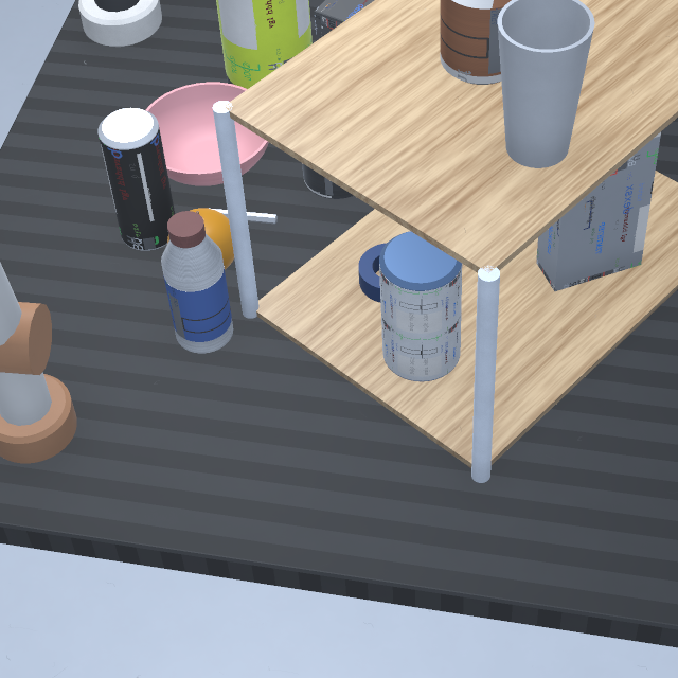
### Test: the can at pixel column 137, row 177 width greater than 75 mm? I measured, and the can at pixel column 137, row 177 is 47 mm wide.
No.

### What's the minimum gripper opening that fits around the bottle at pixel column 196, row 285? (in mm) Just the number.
45

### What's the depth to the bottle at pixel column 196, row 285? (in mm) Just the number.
1147

